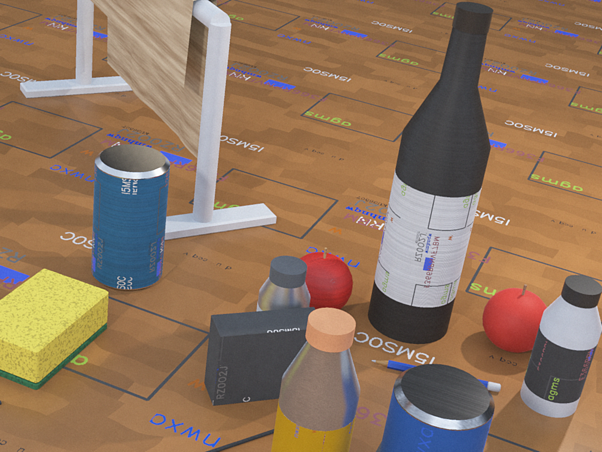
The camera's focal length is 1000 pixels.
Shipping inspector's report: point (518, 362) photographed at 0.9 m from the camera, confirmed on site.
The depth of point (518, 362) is 0.9 m.
